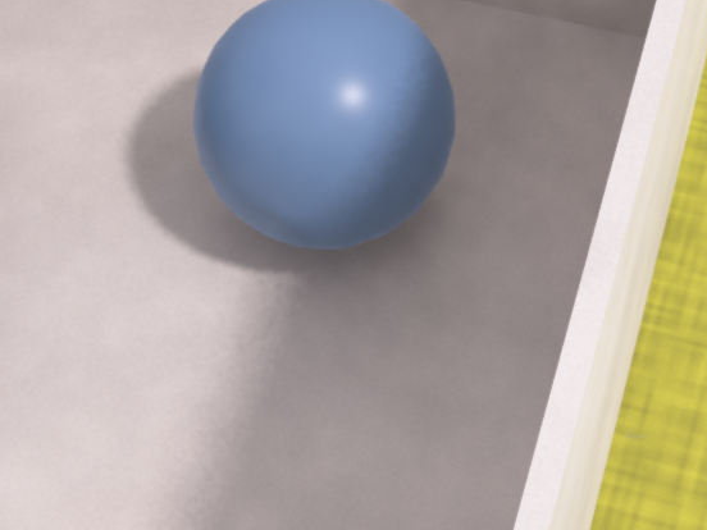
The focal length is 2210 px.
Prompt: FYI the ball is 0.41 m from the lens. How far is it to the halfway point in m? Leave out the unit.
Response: 0.205

